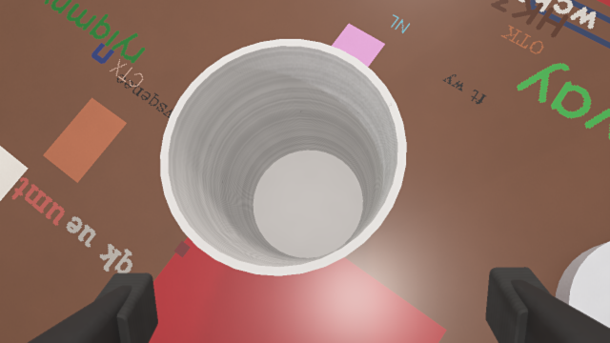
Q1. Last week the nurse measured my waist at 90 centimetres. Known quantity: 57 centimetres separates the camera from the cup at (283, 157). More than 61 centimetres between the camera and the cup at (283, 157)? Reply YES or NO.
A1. NO

